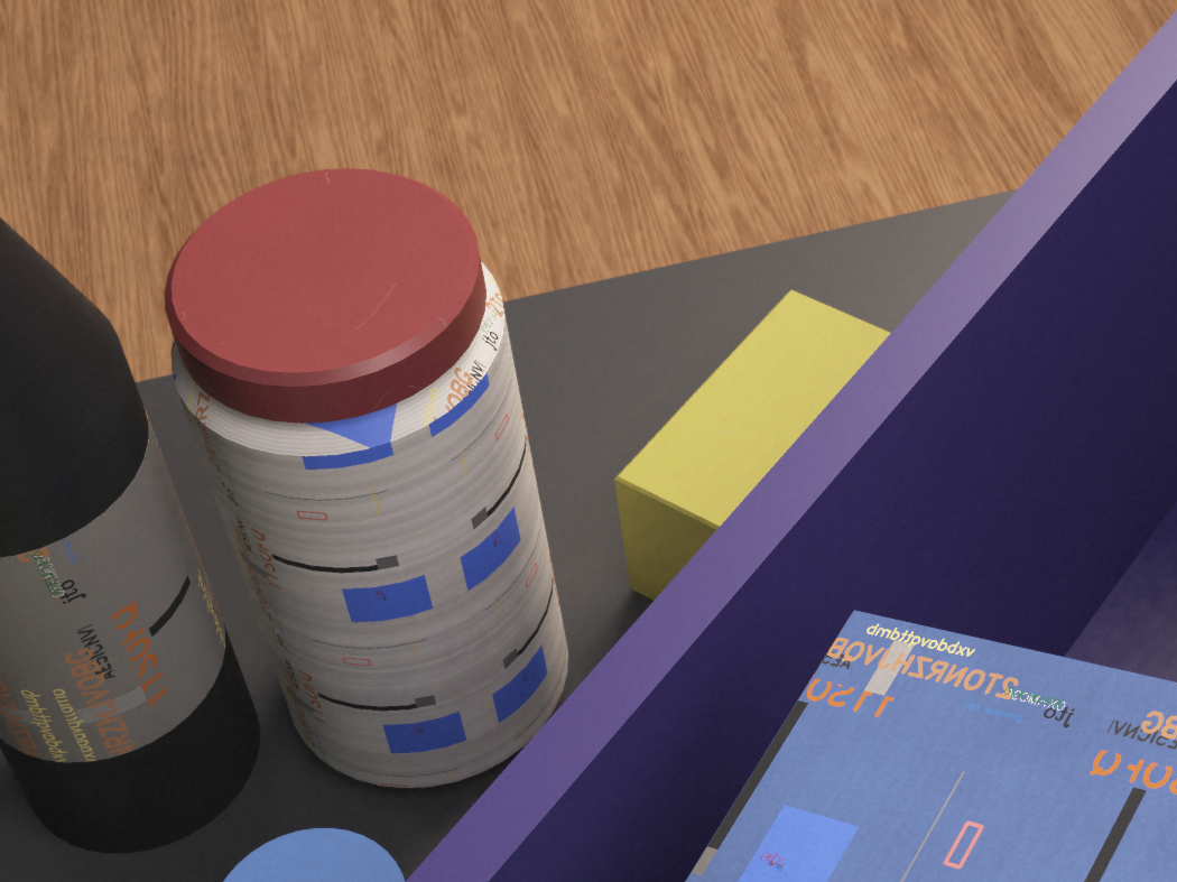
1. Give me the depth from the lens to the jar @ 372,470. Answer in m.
0.478 m.
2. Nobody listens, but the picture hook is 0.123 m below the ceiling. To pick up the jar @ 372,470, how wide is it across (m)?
0.07 m.
